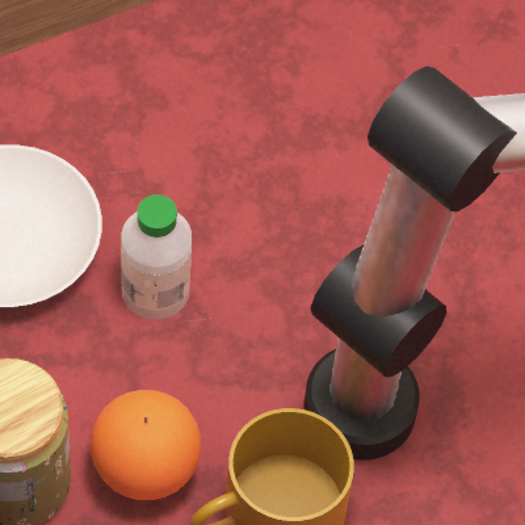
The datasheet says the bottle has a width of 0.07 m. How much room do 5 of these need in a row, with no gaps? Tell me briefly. It works out to 0.35 m.
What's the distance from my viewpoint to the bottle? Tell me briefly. Depth: 2.35 m.
